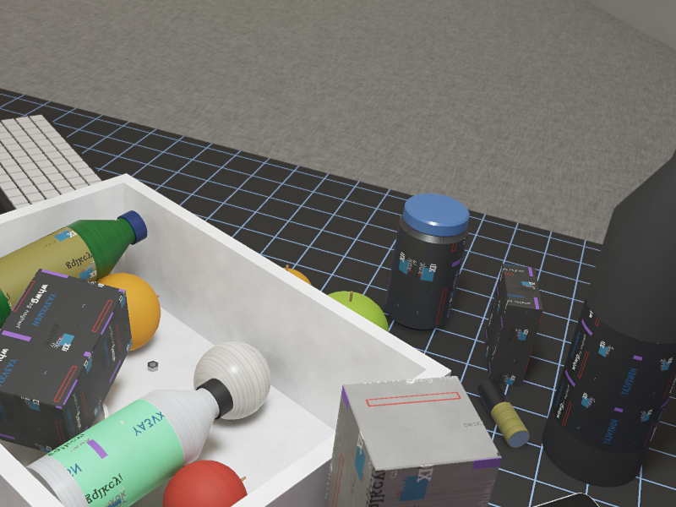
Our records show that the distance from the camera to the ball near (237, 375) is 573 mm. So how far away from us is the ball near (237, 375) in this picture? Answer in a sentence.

Seen from the camera, the ball near (237, 375) lies at a depth of 573 mm.

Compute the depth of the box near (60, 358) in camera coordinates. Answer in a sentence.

Measured from the camera, the box near (60, 358) is 507 mm away.

